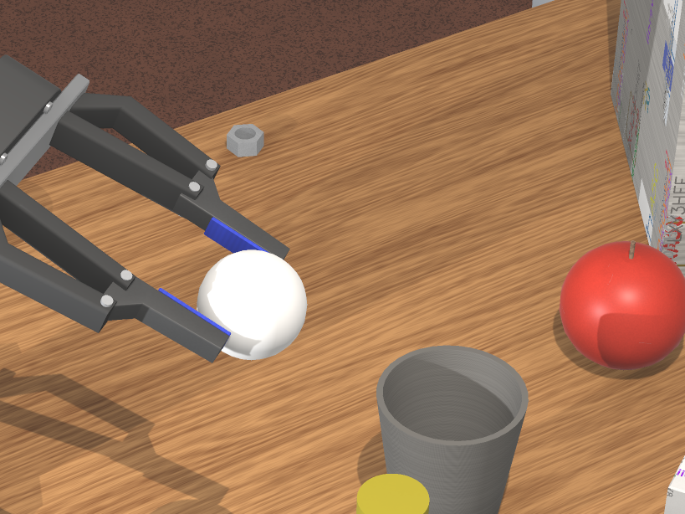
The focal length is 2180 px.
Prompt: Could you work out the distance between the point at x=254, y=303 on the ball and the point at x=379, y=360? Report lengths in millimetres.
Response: 326

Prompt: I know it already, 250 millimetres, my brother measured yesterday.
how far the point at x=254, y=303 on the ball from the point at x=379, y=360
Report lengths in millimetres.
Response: 250

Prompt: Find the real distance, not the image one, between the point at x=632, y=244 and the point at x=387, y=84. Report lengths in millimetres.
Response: 225

